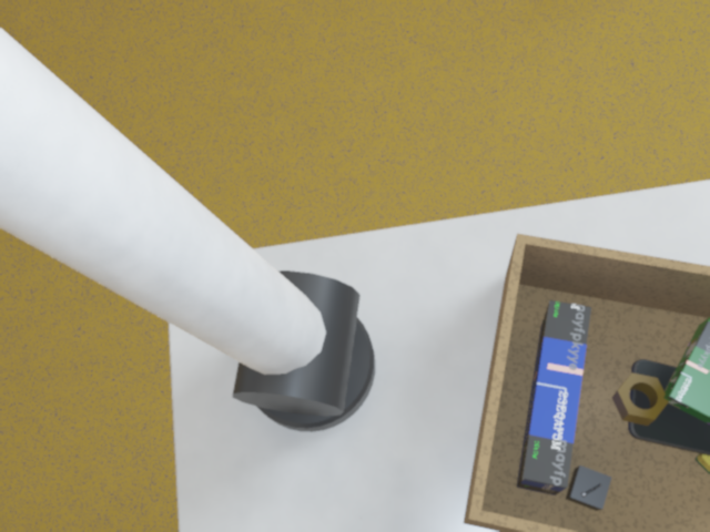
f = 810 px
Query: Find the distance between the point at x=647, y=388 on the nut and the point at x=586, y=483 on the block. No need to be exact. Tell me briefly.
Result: It comes to 11 cm.
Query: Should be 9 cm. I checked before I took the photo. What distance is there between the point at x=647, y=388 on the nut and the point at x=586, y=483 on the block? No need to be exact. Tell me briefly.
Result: You said it's 9 cm.
